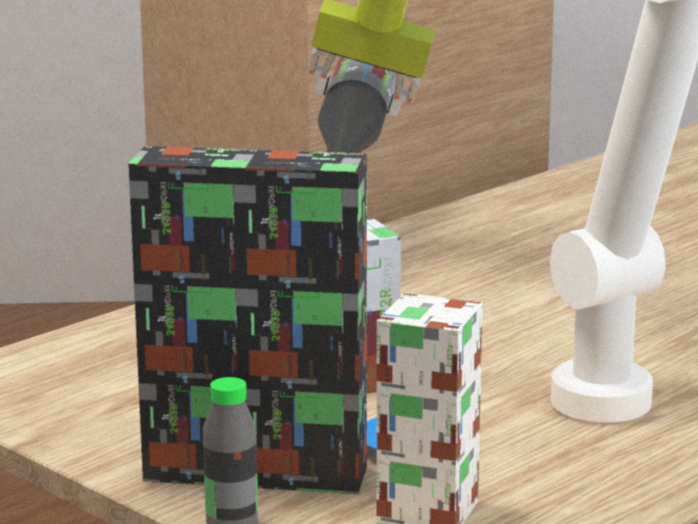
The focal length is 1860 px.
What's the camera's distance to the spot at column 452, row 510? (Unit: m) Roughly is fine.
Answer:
1.6 m.
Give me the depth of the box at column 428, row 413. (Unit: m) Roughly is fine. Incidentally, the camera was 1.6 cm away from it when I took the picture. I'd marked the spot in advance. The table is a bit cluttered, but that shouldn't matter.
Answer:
It looks closer to 1.6 m, so I'd double-check that 1.6 cm.
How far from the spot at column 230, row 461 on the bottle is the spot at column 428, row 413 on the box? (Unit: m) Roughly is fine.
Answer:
0.2 m.
